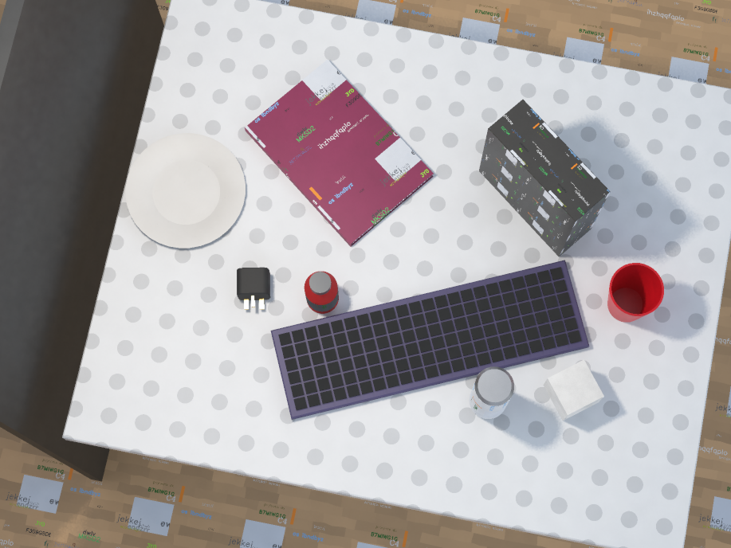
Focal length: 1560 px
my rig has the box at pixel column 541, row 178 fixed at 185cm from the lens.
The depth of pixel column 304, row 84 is 205cm.
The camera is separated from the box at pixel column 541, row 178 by 185cm.
